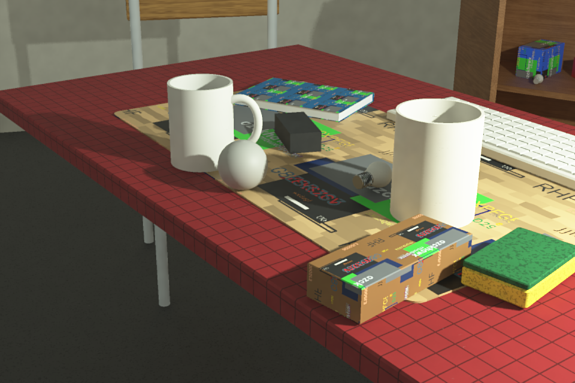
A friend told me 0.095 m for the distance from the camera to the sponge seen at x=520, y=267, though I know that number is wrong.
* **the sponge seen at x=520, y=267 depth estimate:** 0.714 m
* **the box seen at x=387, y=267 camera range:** 0.693 m
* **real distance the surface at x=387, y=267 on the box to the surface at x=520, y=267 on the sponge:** 0.119 m
